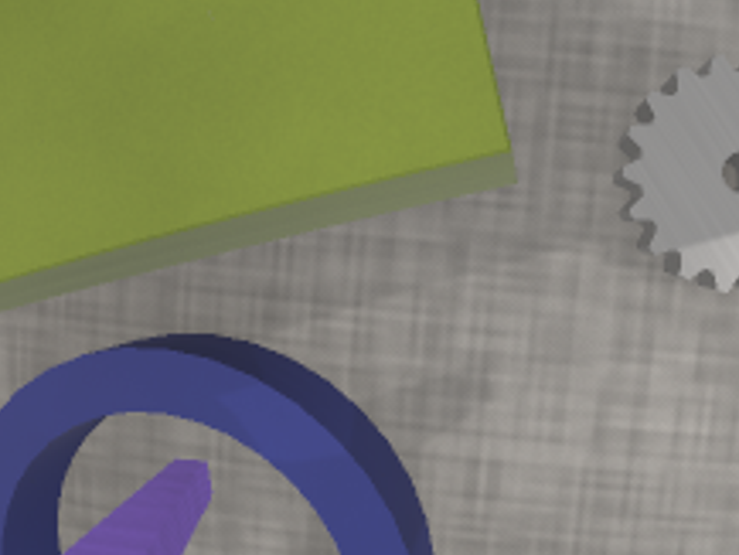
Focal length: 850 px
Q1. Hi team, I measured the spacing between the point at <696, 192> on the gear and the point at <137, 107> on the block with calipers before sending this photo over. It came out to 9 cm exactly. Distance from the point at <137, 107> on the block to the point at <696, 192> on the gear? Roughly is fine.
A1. 9 cm.

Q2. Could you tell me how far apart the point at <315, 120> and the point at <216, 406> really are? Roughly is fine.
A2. 6 cm.

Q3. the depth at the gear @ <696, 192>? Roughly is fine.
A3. 13 cm.

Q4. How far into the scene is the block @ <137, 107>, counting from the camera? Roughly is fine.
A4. 11 cm.

